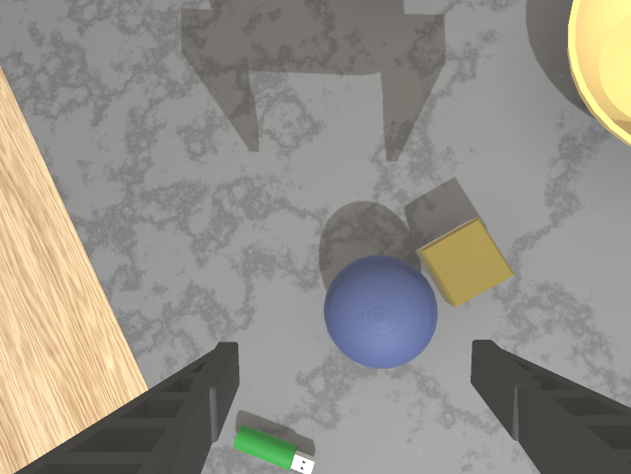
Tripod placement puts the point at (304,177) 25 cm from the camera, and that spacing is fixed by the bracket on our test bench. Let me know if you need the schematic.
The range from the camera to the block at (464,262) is 20.2 cm.
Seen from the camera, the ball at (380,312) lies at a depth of 18.4 cm.
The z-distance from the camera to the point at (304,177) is 25 cm.
